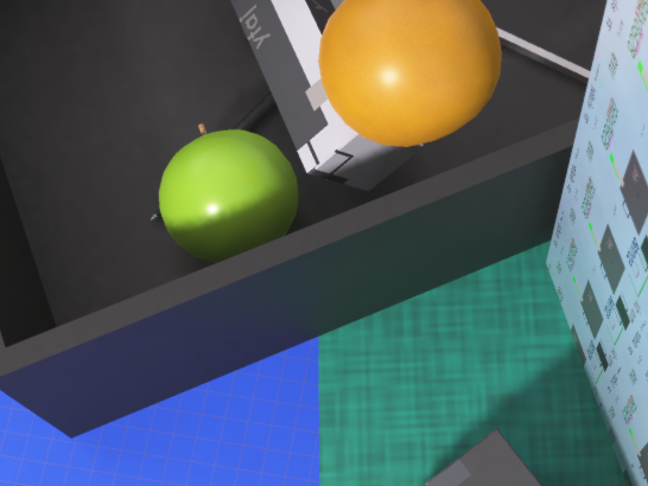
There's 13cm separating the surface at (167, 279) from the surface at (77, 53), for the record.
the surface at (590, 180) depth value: 46.9cm
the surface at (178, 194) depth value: 57.9cm
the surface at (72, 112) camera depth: 65.8cm
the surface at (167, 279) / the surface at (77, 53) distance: 13cm
